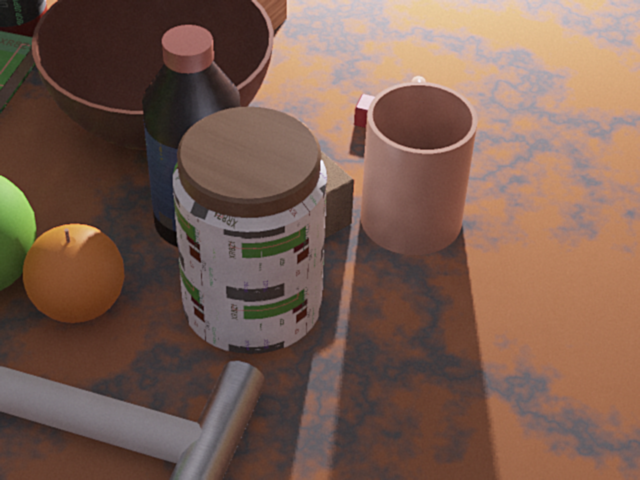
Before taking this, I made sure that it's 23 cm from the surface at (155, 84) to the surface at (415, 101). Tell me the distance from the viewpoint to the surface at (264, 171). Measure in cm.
89.8cm
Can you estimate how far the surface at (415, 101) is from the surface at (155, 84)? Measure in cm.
23cm
